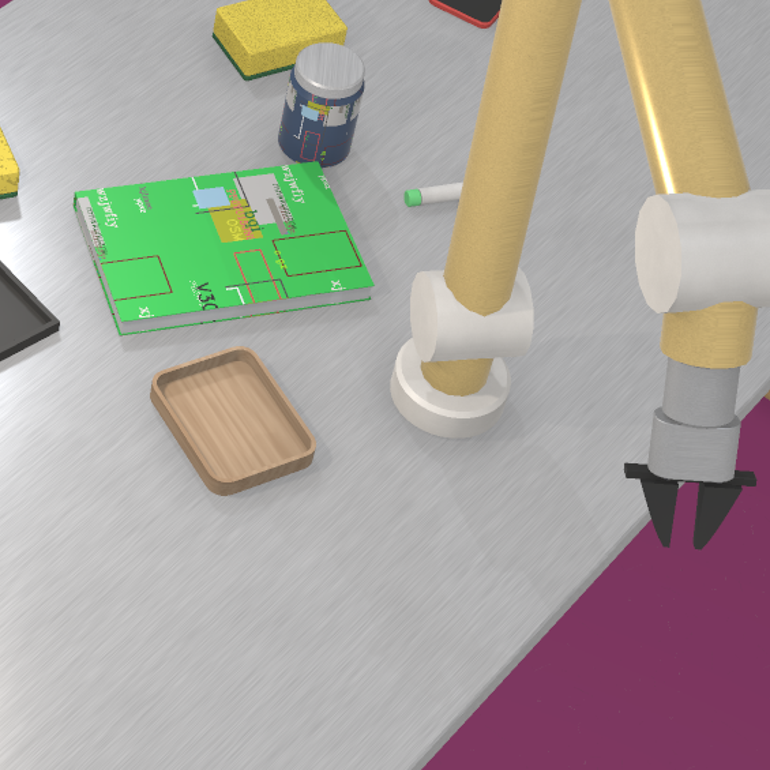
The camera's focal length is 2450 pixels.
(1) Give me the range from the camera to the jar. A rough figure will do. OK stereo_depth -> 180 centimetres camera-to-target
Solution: From what you told me, 180 centimetres.
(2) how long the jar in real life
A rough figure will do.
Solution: 9 centimetres.
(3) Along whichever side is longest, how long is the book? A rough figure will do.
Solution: 19 centimetres end to end.
